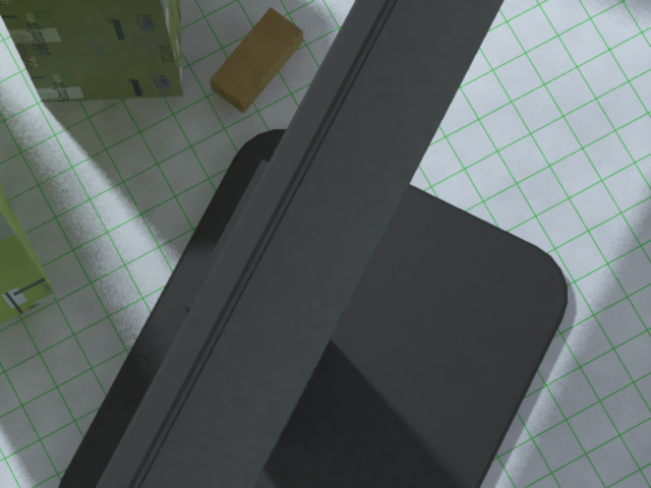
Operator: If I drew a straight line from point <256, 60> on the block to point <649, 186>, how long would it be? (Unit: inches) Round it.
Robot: 8 in
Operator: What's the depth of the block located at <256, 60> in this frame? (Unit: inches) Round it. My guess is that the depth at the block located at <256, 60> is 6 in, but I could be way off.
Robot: 38 in
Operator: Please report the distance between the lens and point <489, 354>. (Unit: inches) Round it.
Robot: 37 in
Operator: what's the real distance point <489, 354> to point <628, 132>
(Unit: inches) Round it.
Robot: 5 in
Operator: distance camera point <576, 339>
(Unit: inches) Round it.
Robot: 37 in
